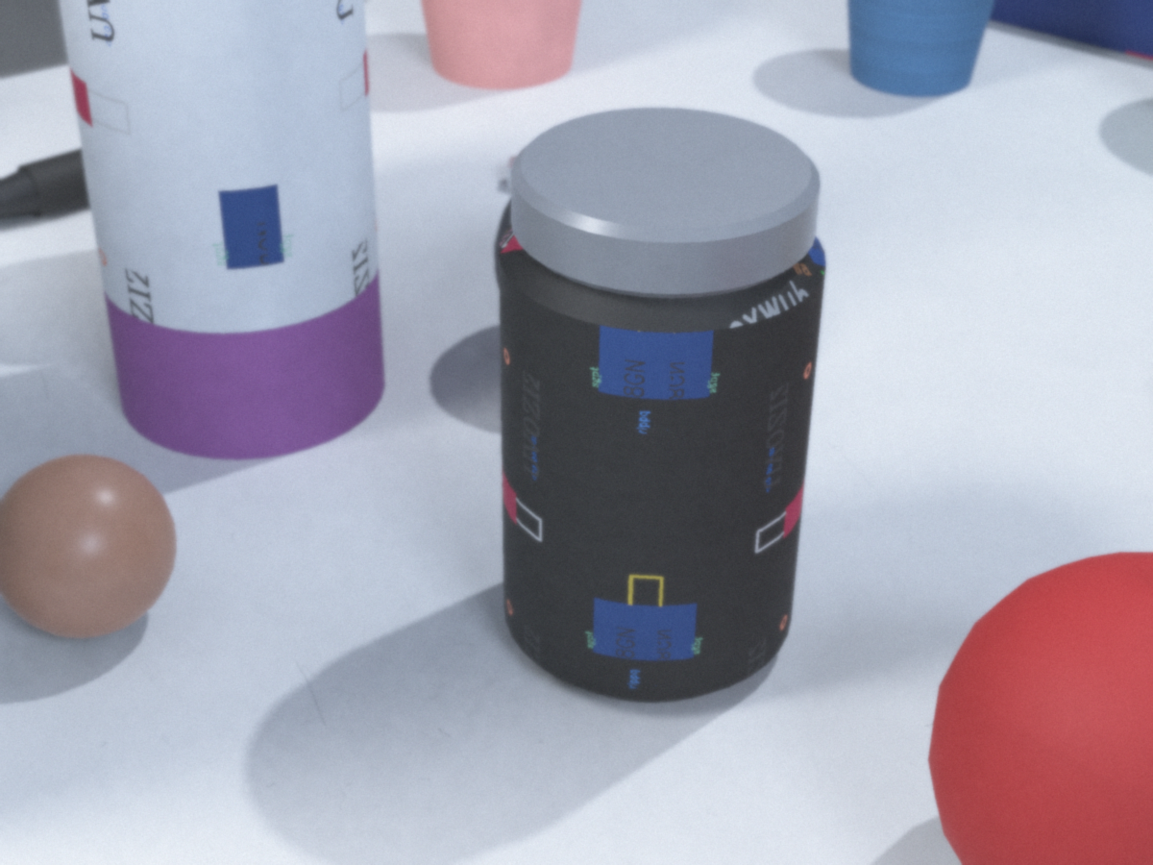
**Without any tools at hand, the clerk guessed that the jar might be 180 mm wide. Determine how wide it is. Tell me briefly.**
The jar has a width of 66 mm.

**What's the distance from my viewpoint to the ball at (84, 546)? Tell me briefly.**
The camera is separated from the ball at (84, 546) by 393 mm.

